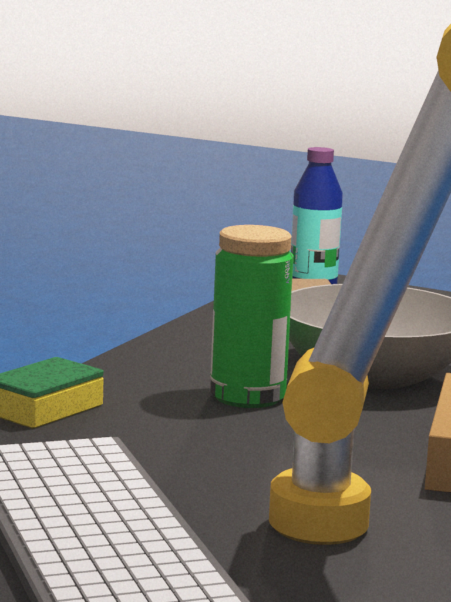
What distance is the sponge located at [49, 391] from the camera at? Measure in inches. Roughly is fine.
54 in.
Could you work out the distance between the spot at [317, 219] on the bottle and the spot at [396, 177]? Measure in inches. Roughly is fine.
29 in.
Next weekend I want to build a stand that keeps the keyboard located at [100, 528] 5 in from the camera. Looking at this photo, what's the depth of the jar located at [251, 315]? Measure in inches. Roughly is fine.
56 in.
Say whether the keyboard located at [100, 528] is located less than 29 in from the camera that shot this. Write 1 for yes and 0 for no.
0
